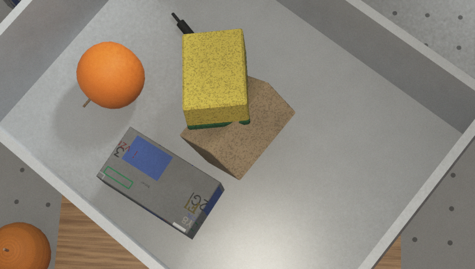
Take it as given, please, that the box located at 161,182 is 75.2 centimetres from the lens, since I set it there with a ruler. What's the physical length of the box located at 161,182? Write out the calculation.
Depth ≈ 75.2 cm (your figure)
Endpoints: (113, 151), (209, 212)
Span in pixels = √((209 - 113)² + (212 - 151)²) = 114 px
Focal length ≈ 840 px
Physical span = depth × span in pixels / focal length = 75.2 × 114 / 840 = 10.2 cm
